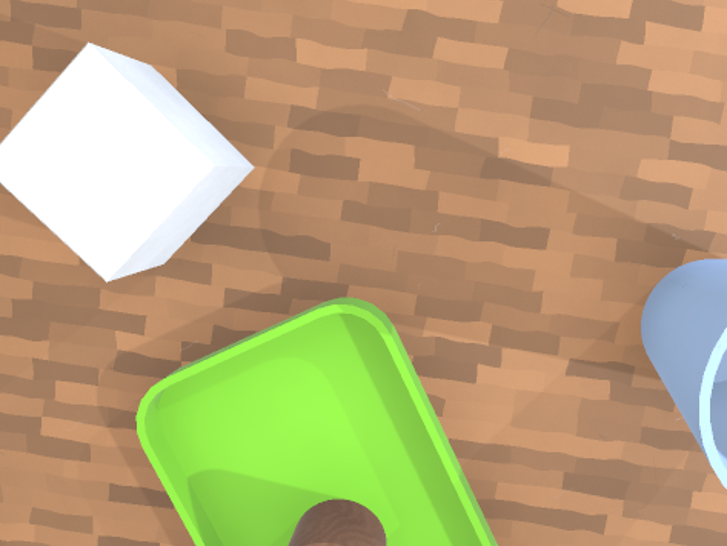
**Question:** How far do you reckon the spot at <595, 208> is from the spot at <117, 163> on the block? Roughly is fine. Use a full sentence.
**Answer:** As the crow flies, the spot at <117, 163> on the block to the spot at <595, 208> is 18 centimeters.

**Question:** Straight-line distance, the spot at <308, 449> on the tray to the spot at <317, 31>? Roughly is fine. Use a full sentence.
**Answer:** The 3D distance between the spot at <308, 449> on the tray and the spot at <317, 31> comes to 17 centimeters.

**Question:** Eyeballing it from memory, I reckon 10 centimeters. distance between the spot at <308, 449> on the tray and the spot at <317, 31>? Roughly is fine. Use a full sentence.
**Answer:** The direct distance between the spot at <308, 449> on the tray and the spot at <317, 31> works out to 17 centimeters.

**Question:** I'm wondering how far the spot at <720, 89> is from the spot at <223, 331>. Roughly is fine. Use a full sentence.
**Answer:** Going straight from the spot at <223, 331> to the spot at <720, 89> covers 22 centimeters.

